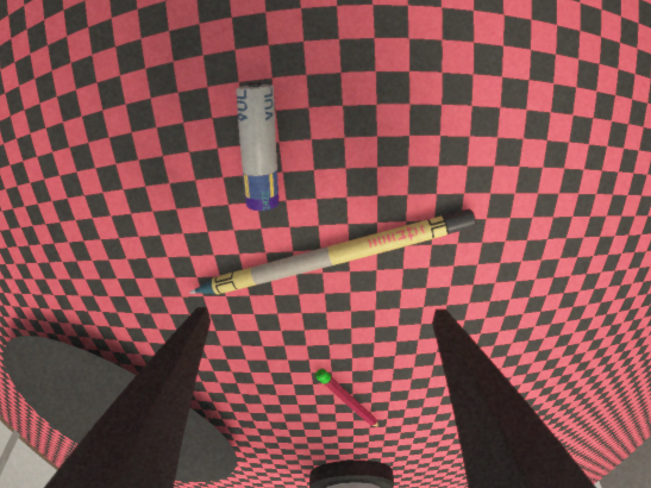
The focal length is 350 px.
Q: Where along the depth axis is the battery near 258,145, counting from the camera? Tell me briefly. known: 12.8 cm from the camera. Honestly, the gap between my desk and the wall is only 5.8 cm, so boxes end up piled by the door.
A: 12.8 cm.
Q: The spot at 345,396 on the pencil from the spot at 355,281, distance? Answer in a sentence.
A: I get 9.6 cm.
